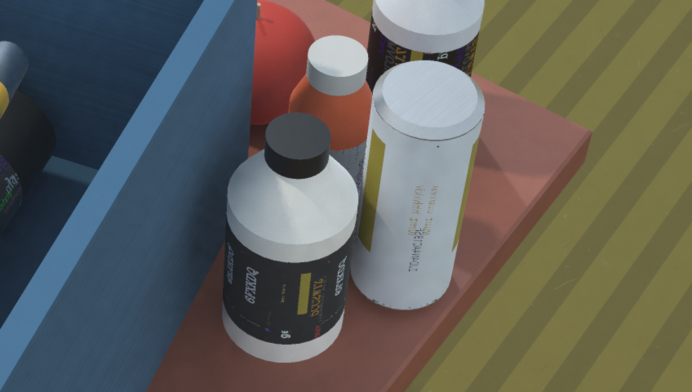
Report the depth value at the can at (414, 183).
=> 79.8cm
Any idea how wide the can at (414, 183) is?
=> 5.2cm
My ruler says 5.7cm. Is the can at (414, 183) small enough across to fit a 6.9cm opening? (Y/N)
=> Y
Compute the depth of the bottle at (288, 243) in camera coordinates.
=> 85.3cm
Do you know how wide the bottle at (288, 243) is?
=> 6.6cm
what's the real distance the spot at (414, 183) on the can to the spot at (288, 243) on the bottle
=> 7.5cm
